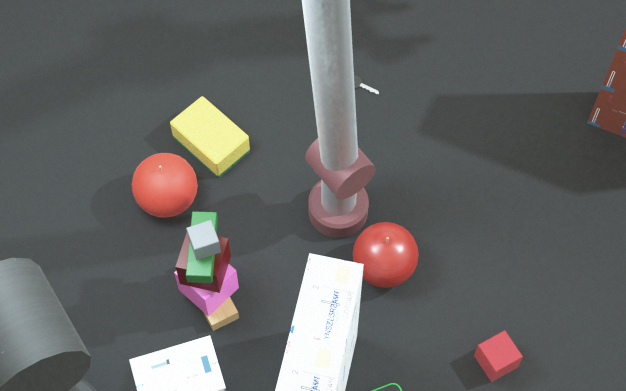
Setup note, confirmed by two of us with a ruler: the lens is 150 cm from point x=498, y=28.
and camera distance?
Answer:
150 cm
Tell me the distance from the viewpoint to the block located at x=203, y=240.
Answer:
117.4 cm
